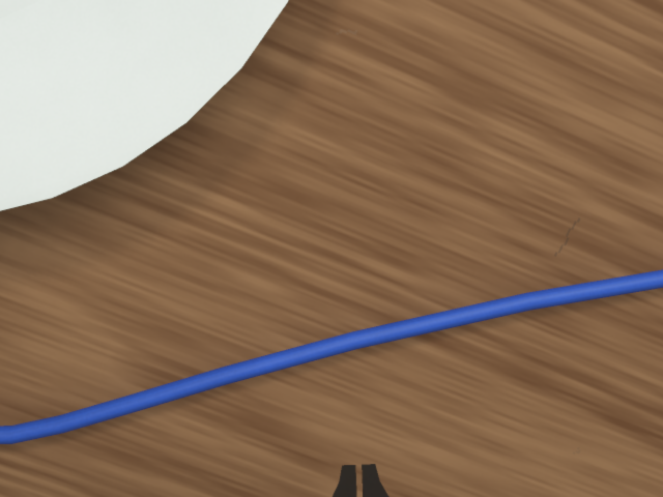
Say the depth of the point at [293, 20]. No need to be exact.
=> 8 inches.
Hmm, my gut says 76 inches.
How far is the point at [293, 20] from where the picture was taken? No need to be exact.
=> 8 inches.
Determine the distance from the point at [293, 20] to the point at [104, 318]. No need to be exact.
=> 4 inches.
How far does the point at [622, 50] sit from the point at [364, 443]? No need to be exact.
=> 5 inches.
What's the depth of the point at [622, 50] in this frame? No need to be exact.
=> 8 inches.
